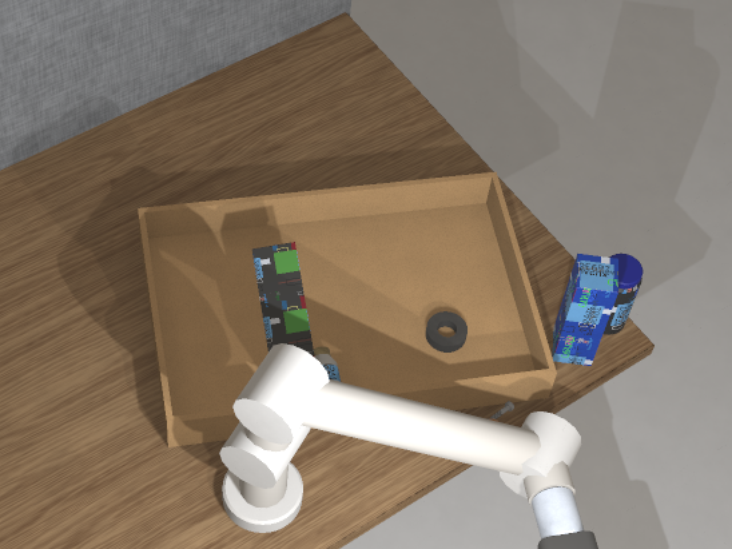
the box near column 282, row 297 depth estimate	2.4 m
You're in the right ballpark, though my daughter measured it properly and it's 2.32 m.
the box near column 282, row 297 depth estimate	2.32 m
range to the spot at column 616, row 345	2.46 m
